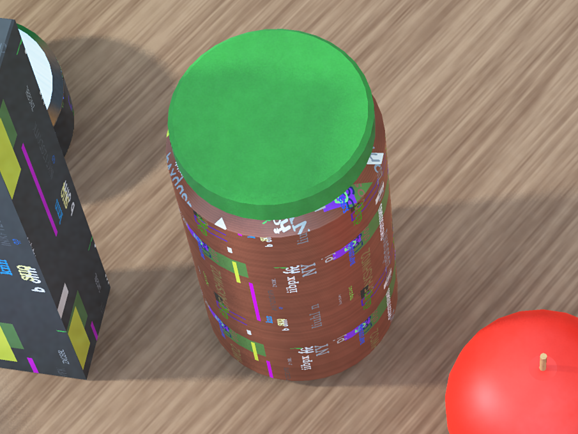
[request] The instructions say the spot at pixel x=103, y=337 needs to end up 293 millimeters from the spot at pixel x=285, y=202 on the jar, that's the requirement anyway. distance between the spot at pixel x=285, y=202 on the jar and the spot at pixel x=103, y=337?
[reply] 174 millimeters
